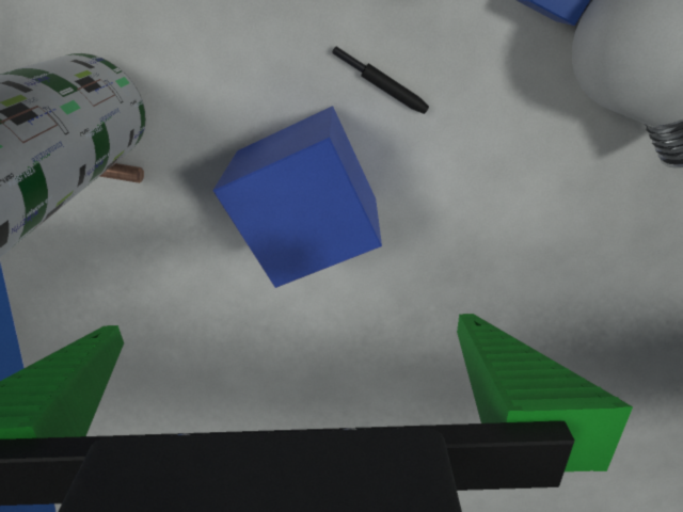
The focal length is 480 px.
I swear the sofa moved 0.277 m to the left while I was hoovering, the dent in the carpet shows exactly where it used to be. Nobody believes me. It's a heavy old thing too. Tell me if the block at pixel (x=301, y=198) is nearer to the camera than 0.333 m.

yes

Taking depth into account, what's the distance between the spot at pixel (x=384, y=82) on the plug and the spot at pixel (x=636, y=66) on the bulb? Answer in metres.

0.107 m

